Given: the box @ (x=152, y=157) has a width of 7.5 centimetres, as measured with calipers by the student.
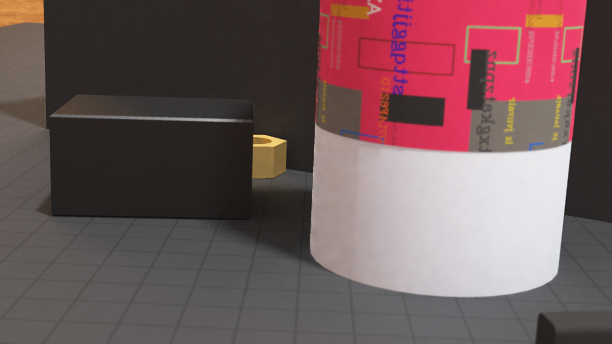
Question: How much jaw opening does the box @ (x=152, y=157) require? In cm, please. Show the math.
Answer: Physical size: about 7.5 cm, as given
There's nothing to calculate: the width is 7.5 cm.
